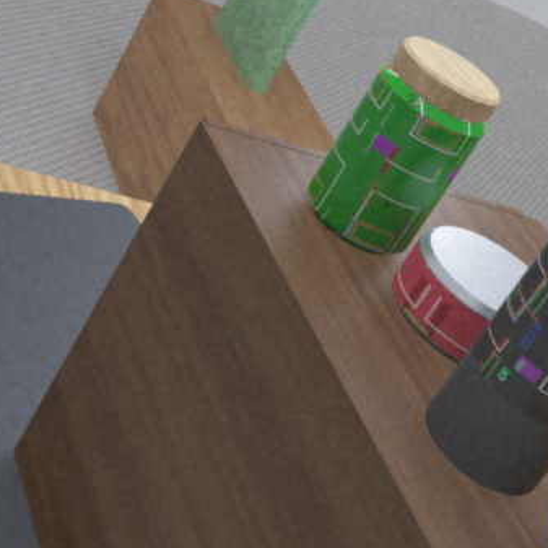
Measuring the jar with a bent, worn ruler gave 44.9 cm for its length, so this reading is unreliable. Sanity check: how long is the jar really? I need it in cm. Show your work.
Depth ≈ 63.6 cm
Edge pixels: (344, 241), (460, 57)
Size in the image = √((460 − 344)² + (241 − 57)²) = 218 px
Focal length ≈ 1230 px
True size = depth × size in the image / focal length = 63.6 × 218 / 1230 = 11.3 cm
